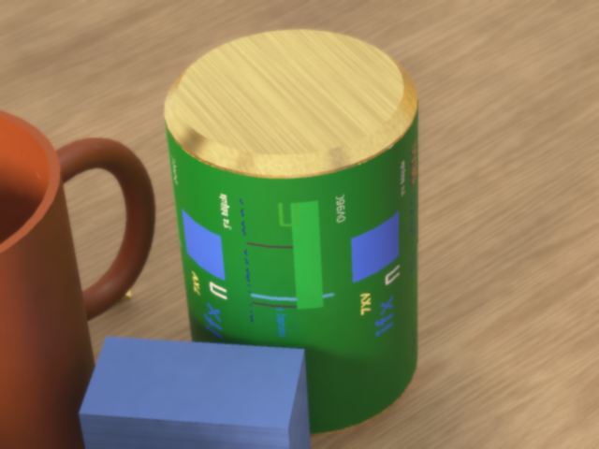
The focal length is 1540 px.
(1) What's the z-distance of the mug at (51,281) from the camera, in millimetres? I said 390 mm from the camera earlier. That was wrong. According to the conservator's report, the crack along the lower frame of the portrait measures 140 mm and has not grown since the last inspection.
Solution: The depth is 439 mm.
